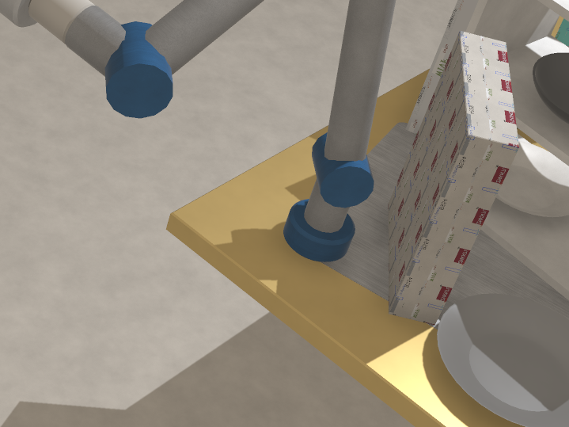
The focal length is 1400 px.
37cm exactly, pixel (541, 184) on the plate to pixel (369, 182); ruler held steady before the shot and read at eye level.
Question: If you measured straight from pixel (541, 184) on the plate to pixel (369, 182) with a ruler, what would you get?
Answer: 37cm

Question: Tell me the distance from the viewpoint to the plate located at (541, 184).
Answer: 185cm

